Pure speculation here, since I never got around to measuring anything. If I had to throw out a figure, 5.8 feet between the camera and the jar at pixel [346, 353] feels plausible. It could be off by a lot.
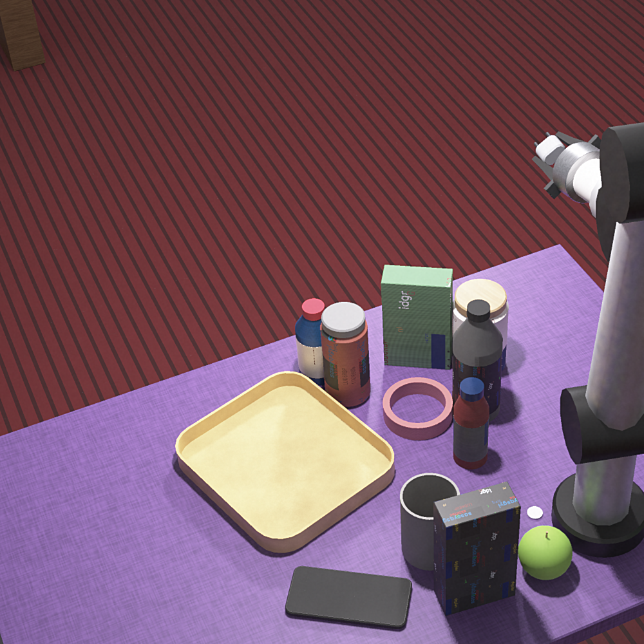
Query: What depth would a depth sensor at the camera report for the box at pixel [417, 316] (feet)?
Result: About 6.1 feet.
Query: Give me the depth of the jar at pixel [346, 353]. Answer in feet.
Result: I'd say 5.9 feet.
